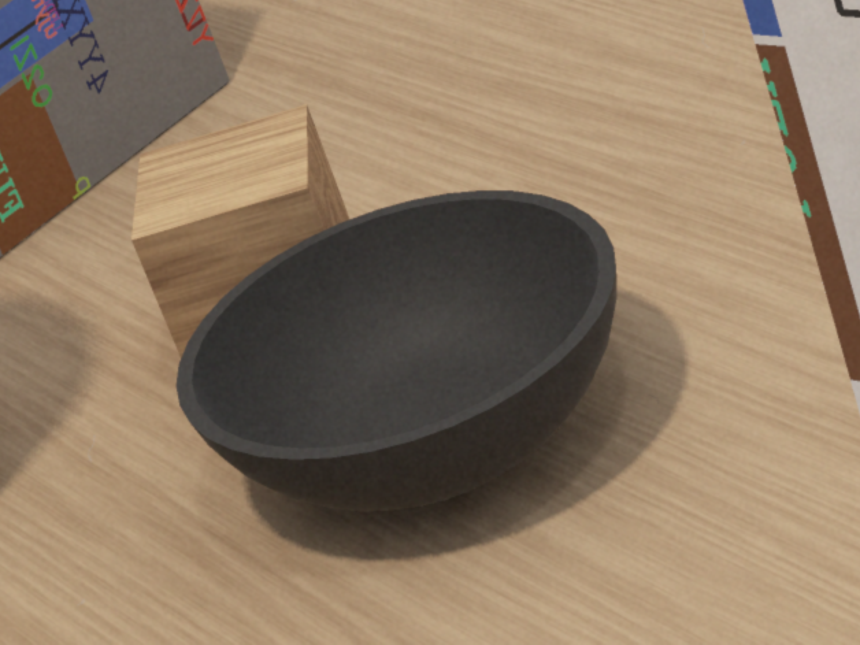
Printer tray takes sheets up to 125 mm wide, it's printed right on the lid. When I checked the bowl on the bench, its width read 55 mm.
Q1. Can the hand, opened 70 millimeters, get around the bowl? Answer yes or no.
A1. Yes.

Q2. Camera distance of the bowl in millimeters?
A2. 385

